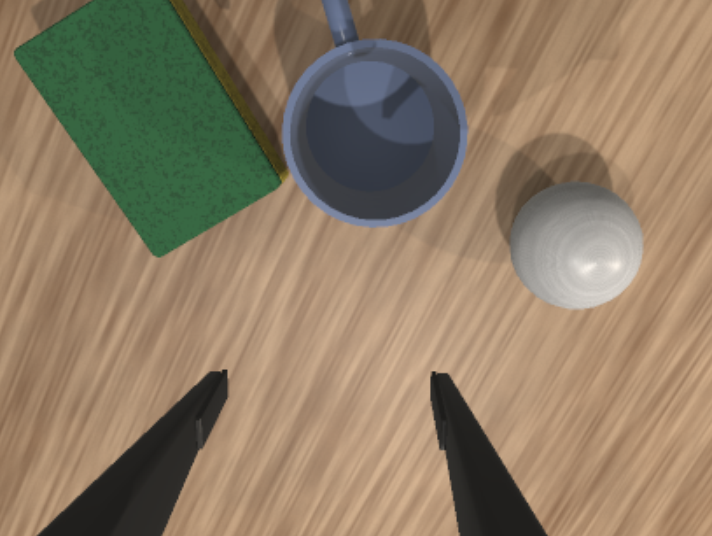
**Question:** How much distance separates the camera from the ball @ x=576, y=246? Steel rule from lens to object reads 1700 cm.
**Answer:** It looks closer to 26.3 cm, so I'd double-check that 1700 cm.

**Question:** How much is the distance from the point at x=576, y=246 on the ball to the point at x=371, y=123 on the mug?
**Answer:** 11.9 cm

